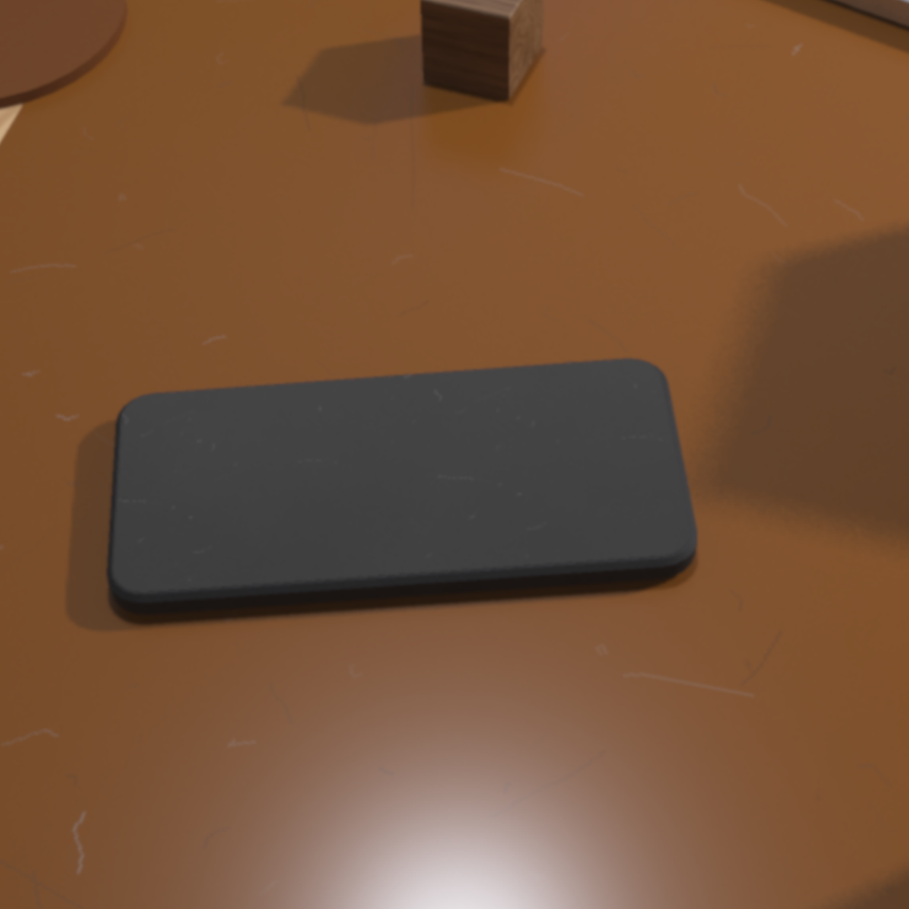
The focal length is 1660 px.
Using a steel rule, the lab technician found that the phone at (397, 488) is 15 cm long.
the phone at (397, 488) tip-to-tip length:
15 cm
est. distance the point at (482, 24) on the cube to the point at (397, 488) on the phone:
17.6 cm
